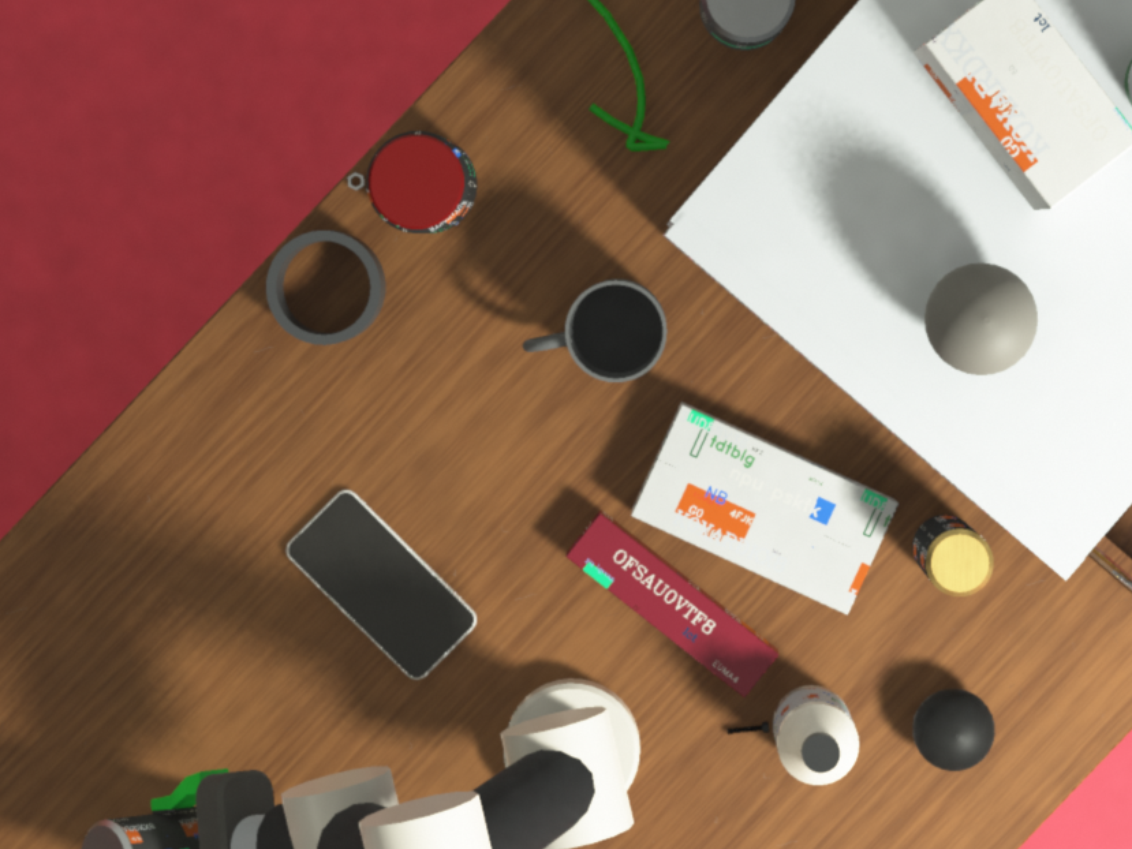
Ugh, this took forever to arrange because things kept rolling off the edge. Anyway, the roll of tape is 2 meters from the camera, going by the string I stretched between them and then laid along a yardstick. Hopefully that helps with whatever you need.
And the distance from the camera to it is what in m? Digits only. 2
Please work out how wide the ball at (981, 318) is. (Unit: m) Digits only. 0.05
